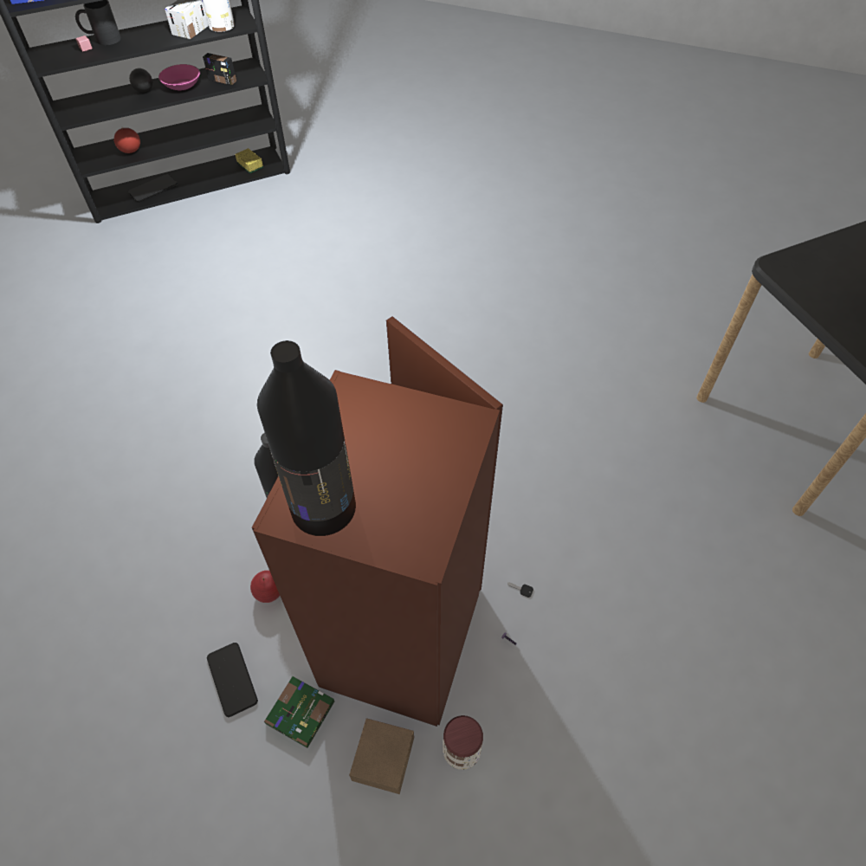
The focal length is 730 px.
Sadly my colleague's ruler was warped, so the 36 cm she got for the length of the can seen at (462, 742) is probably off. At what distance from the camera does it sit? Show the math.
Actual size ≈ 10.5 cm
Opposite edges: (461, 769), (464, 715)
Size in pixels = √((464 − 461)² + (769 − 715)²) = 54 px
Depth = focal length × actual size / size in pixels = 730 × 10.5 / 54 = 141.9 cm
